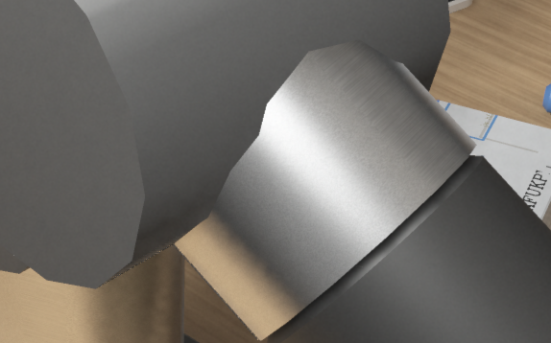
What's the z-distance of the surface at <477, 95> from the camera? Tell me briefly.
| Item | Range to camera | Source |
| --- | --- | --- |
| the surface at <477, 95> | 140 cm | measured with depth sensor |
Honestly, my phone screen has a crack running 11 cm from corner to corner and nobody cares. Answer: I'll go with the given 140 cm.
